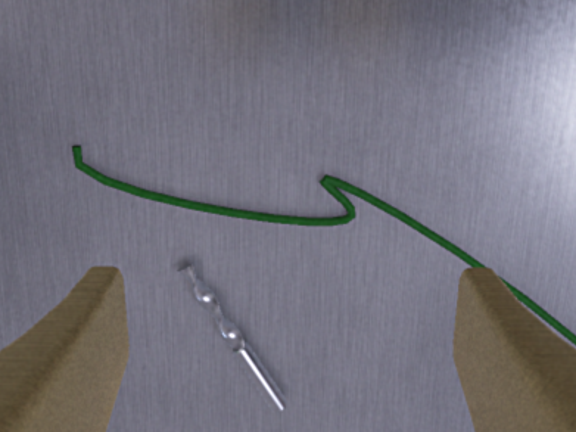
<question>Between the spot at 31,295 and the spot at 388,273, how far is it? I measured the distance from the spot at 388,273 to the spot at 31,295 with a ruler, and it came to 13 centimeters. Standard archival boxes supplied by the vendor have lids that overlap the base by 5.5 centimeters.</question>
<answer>13 centimeters</answer>
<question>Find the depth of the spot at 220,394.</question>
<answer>Approximately 29.6 centimeters</answer>
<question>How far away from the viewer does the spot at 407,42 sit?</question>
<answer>Approximately 24.5 centimeters</answer>
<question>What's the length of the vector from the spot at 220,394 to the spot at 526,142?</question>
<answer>Approximately 14.7 centimeters</answer>
